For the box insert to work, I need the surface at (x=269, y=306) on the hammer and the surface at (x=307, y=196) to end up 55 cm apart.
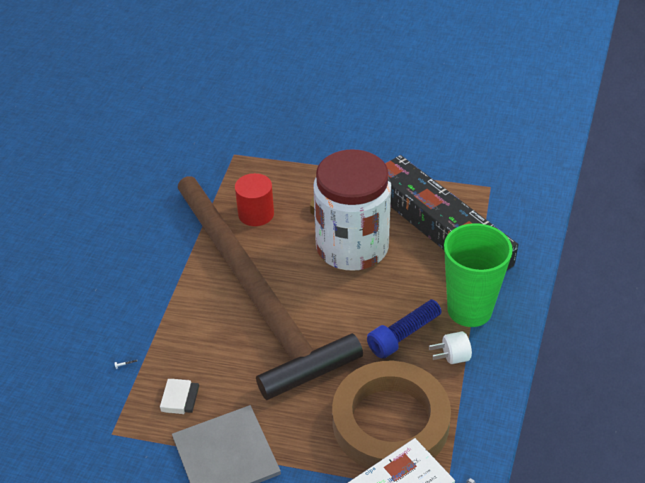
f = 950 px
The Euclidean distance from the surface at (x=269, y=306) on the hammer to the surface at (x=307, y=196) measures 20 cm.
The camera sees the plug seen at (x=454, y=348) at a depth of 97 cm.
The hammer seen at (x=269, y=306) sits 101 cm from the camera.
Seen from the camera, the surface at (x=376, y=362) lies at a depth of 96 cm.
